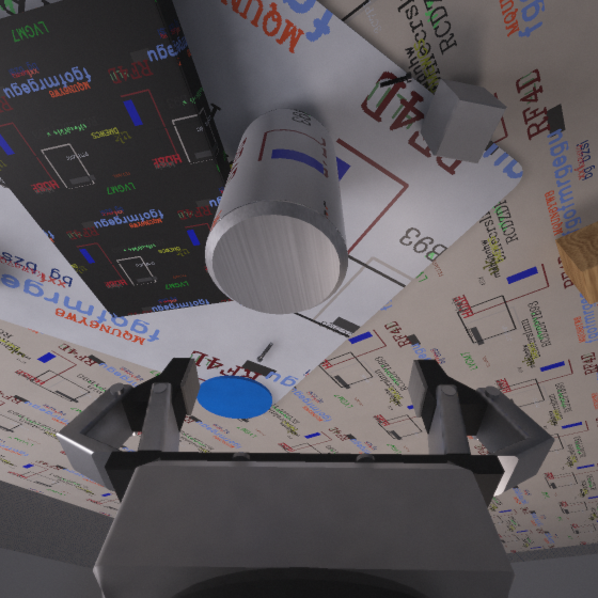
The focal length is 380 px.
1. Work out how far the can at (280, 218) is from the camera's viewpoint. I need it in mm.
Roughly 152 mm from the viewpoint.
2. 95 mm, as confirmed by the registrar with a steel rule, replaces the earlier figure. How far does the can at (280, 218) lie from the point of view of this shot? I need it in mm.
The stated value is 95 mm.
